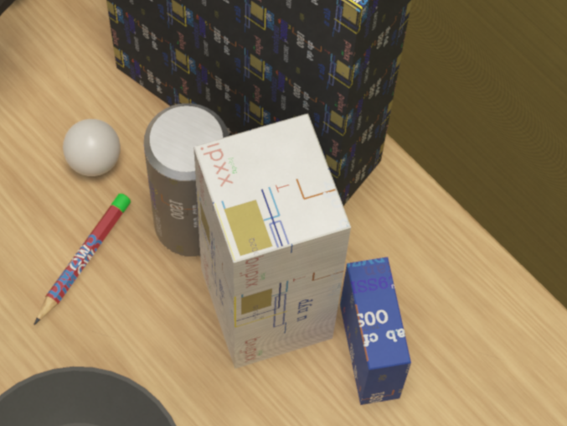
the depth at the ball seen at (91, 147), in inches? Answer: 42 inches.
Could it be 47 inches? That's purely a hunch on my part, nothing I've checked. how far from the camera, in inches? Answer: 42 inches.
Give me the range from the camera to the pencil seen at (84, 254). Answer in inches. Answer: 41.9 inches.
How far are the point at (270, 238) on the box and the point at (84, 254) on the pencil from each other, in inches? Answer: 9.1 inches.
